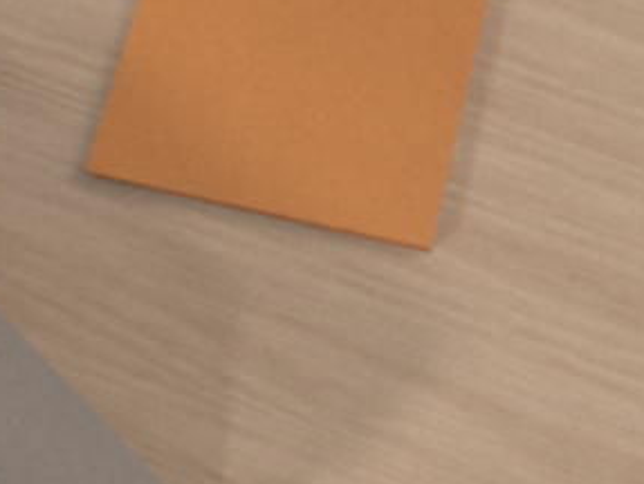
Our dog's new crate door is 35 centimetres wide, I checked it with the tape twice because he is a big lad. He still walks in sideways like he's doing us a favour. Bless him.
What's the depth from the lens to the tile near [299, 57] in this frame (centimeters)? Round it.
Roughly 19 centimetres.
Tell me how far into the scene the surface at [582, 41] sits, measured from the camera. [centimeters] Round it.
I'd say 19 centimetres.
